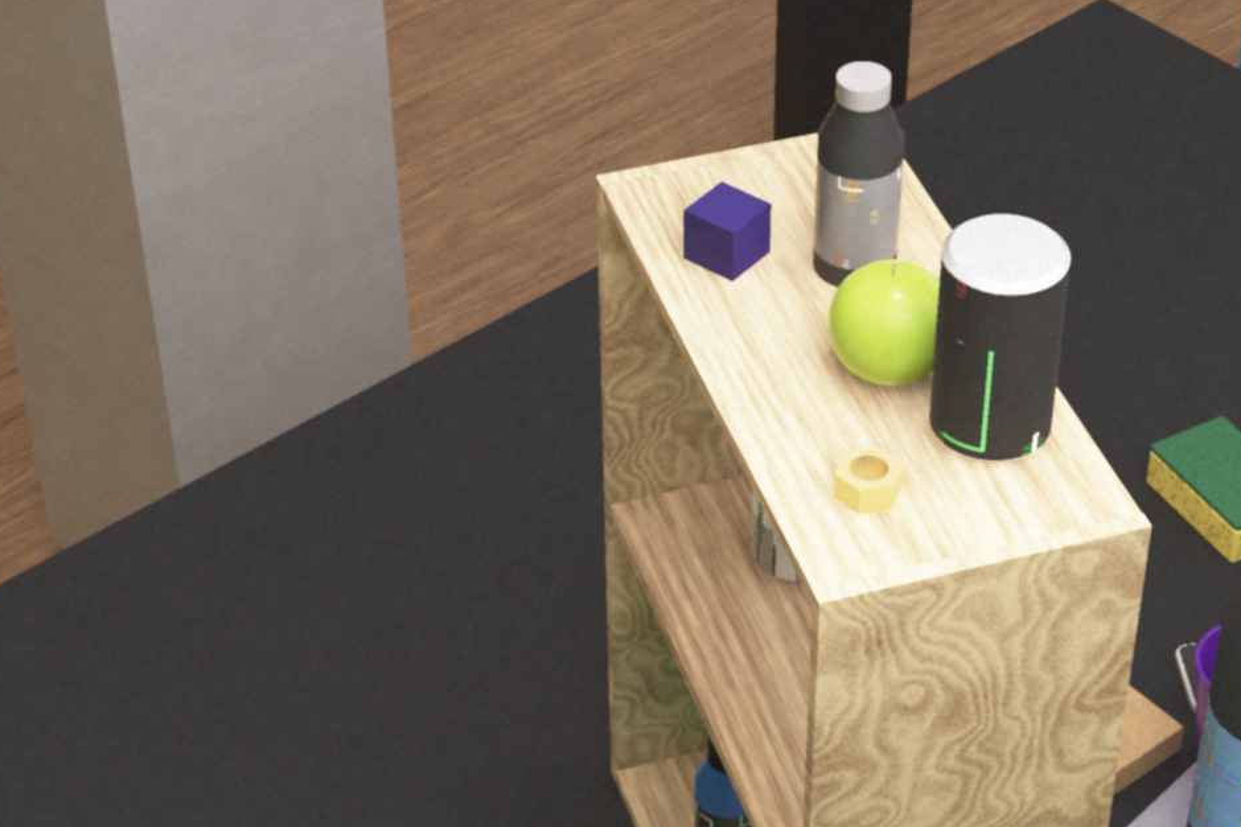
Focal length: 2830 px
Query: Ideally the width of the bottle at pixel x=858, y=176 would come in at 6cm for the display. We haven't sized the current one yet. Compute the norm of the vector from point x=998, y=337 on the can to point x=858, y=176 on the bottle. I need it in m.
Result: approx. 0.17 metres
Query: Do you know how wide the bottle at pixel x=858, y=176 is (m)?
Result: approx. 0.05 metres
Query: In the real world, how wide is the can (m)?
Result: approx. 0.06 metres
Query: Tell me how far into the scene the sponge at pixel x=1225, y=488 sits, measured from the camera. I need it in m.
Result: approx. 2.23 metres
